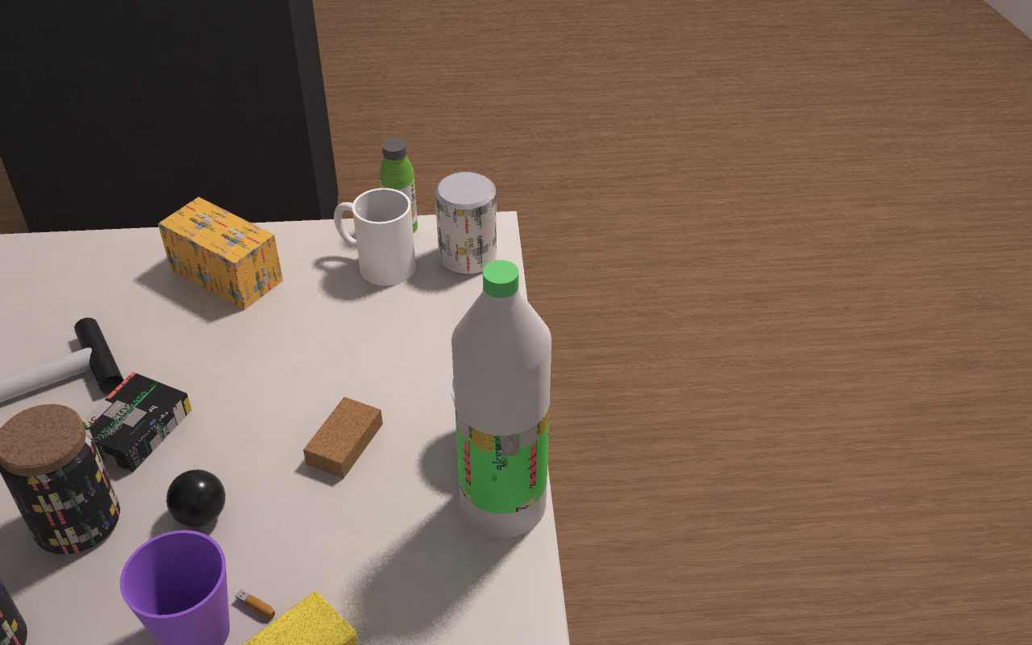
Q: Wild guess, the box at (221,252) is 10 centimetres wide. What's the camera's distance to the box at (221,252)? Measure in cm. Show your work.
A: Actual span ≈ 9.6 cm
Opposite edges: (202, 285), (239, 217)
Span in pixels = sqrt((239 - 202)^2 + (285 - 217)^2) = 77 px
Focal length ≈ 1100 px
Depth = focal length * actual span / span in pixels = 1100 * 9.6 / 77 = 137.1 cm
